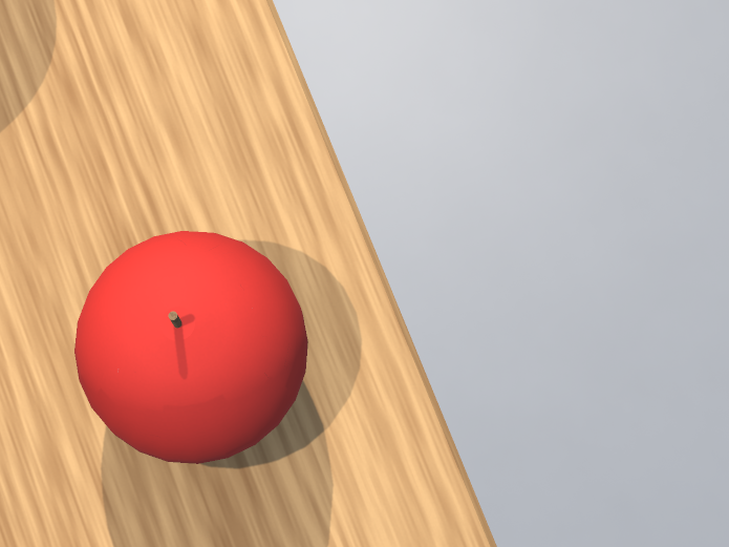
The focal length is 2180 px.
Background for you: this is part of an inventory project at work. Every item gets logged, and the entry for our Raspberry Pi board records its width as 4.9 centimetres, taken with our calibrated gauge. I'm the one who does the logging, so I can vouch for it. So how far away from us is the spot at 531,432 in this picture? 151.2 centimetres
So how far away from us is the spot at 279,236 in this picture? 67.8 centimetres
